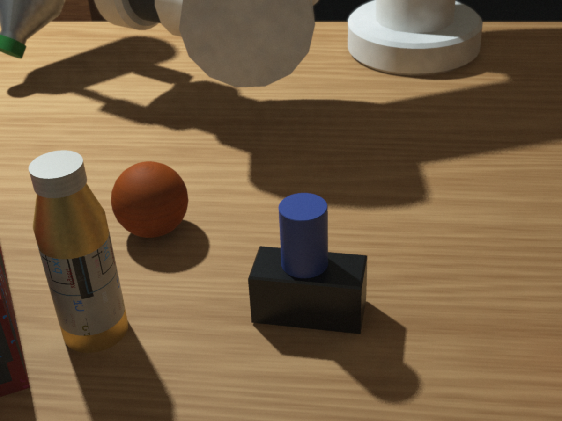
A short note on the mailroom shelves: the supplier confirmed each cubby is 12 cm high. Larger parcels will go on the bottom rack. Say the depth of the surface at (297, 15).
62.5 cm
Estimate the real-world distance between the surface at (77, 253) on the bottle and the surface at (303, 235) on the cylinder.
13.2 cm
